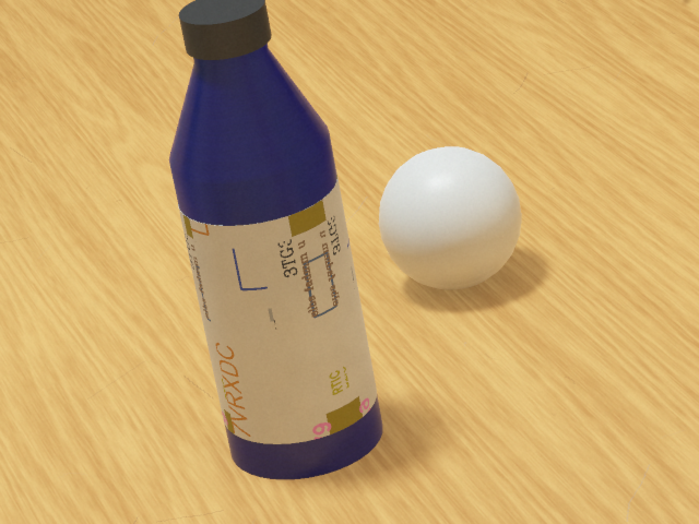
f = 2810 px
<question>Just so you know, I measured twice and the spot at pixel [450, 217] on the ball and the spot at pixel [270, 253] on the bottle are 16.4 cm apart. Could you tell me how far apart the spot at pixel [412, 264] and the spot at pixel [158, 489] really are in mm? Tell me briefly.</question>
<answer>Straight line: 179 millimetres.</answer>
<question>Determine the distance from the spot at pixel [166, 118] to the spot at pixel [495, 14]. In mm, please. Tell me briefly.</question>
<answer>It comes to 209 millimetres.</answer>
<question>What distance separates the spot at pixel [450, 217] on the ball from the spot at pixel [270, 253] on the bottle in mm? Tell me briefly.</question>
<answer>Based on your figure, 164 millimetres.</answer>
